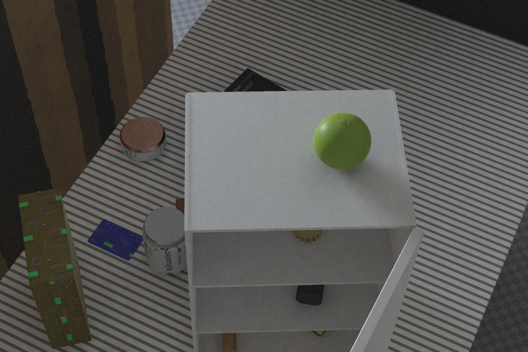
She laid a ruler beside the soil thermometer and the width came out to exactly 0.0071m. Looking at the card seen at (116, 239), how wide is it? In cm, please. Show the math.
Distance from the camera ≈ 164.5 cm
Edges: (109, 252), (121, 226)
Size in the image = sqrt((121 - 109)^2 + (252 - 226)^2) = 29 px
Focal length ≈ 940 px
Actual size = distance from the camera * size in the image / focal length = 164.5 * 29 / 940 = 5.1 cm
